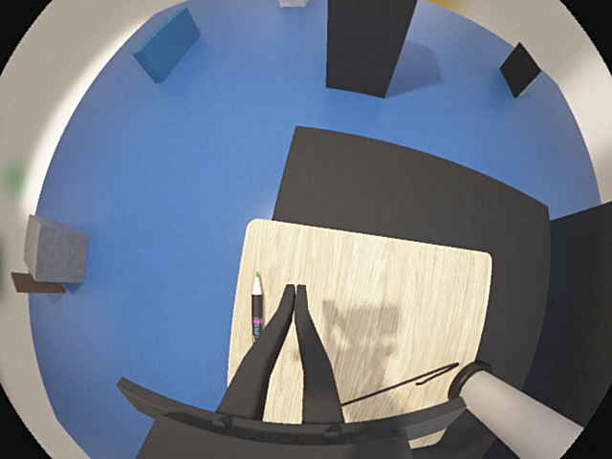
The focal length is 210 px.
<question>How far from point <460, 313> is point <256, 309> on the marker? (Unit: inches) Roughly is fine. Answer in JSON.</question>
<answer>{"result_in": 12}</answer>
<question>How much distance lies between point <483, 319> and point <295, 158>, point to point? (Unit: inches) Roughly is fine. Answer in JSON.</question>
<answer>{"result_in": 16}</answer>
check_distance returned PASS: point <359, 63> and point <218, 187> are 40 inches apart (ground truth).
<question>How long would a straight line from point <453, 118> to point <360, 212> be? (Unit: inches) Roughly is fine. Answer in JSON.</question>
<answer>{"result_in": 56}</answer>
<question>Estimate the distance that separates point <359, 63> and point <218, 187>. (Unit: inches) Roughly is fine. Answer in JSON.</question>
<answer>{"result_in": 40}</answer>
